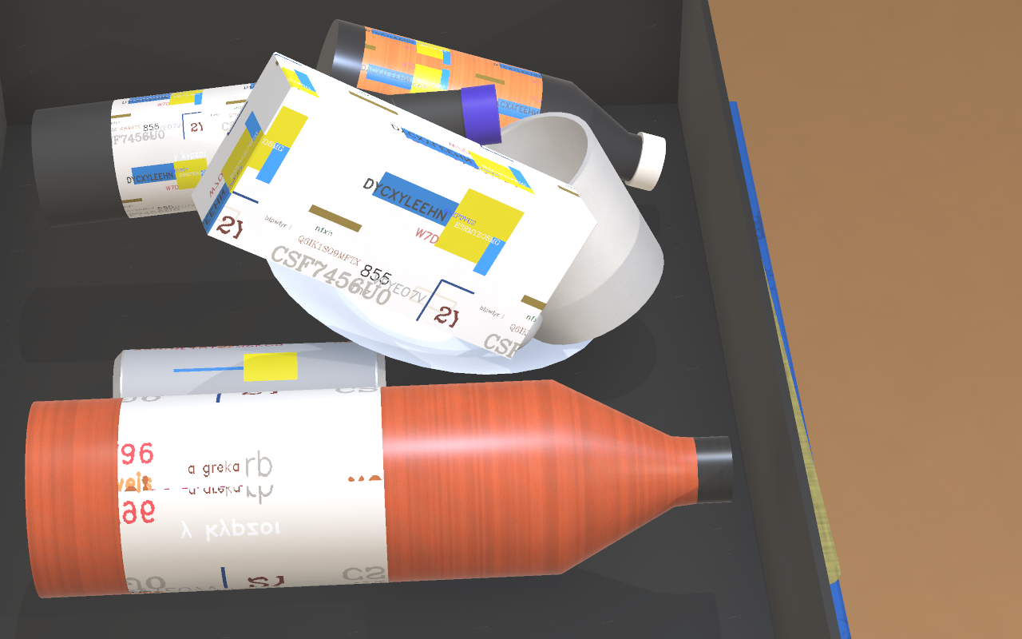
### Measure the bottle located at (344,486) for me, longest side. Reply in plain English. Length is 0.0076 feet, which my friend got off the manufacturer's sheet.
It looks closer to 1 foot, so I'd double-check that 0.0076 feet.

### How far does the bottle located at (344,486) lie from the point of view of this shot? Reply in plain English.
I'd say 3.9 feet.

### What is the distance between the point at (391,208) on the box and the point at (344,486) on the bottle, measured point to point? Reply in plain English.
Looks like 0.5 feet.

